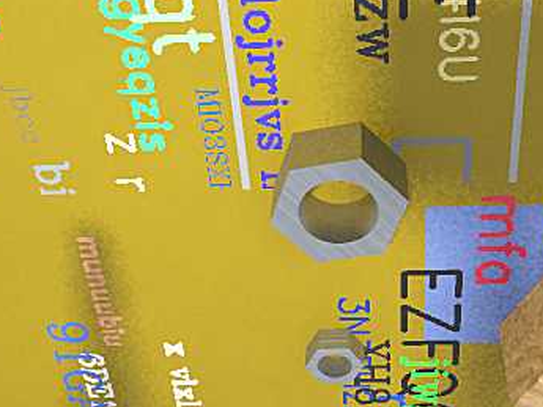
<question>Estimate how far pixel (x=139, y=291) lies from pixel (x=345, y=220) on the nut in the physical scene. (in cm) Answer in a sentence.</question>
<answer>Taking depth into account, pixel (x=345, y=220) on the nut and pixel (x=139, y=291) are 6 centimetres apart.</answer>
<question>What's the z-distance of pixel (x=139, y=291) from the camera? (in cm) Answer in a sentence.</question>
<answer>The camera sees pixel (x=139, y=291) at a depth of 24 centimetres.</answer>
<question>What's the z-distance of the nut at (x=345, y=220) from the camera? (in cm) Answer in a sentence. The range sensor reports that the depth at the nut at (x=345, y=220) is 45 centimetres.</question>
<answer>The z-distance from the camera to the nut at (x=345, y=220) is 45 centimetres.</answer>
